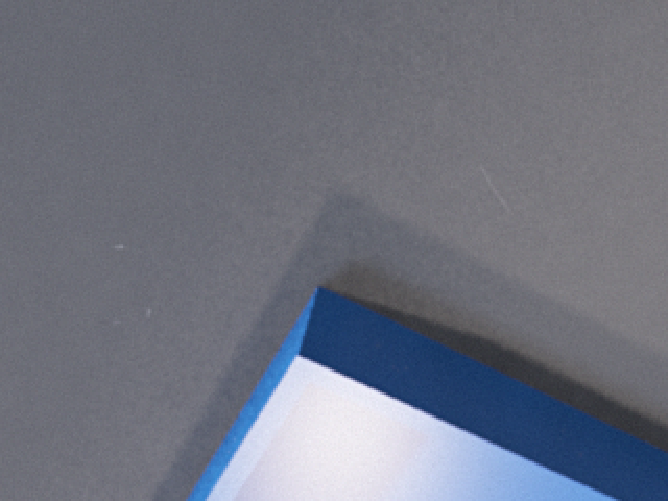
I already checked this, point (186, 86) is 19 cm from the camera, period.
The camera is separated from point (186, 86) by 19 cm.
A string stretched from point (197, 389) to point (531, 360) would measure 7.2 cm.
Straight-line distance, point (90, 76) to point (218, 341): 6 cm.
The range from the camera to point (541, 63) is 17.6 cm.
